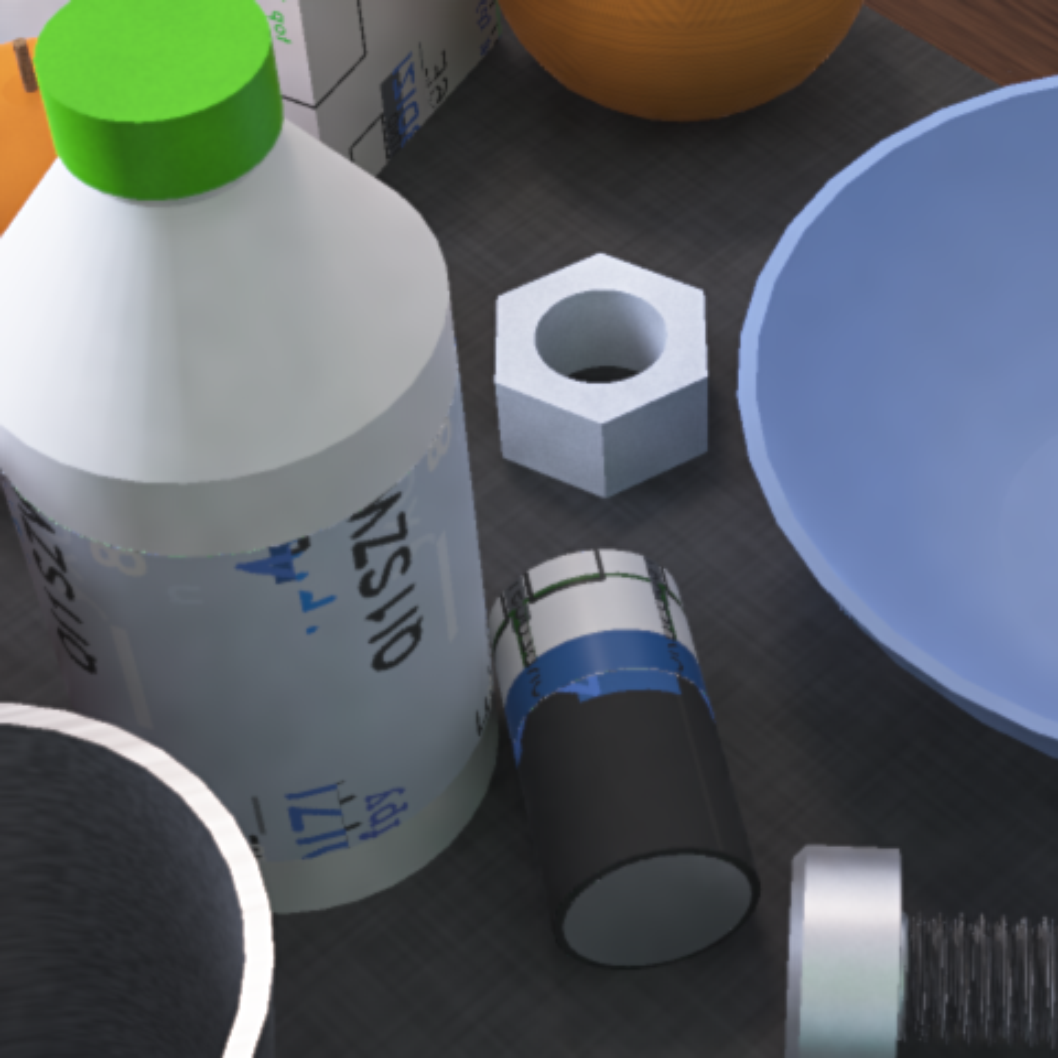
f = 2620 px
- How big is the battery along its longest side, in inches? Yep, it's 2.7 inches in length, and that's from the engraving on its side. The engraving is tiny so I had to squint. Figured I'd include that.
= 2.7
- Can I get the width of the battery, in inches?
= 1.3
